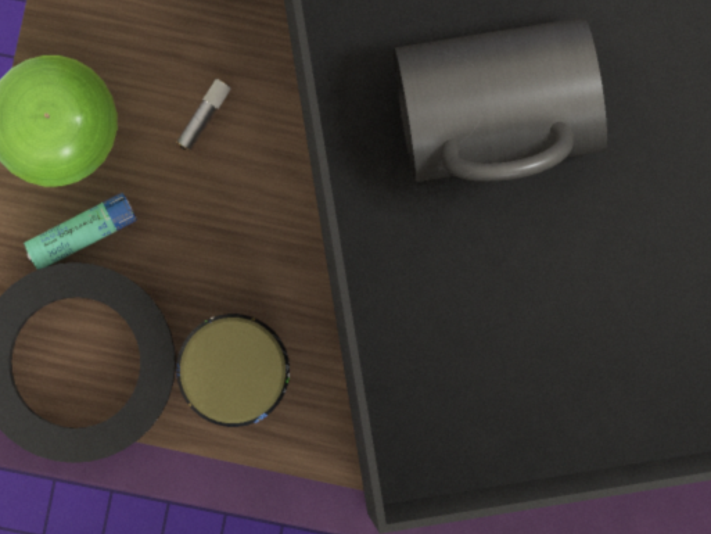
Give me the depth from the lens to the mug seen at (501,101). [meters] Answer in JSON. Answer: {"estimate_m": 1.84}
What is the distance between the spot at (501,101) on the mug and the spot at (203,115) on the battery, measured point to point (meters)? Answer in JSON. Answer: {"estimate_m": 0.18}
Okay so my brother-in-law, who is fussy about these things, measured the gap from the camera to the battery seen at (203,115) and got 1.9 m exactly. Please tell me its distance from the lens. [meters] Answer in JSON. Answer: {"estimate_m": 1.9}
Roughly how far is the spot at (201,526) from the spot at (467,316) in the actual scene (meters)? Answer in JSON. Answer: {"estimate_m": 0.73}
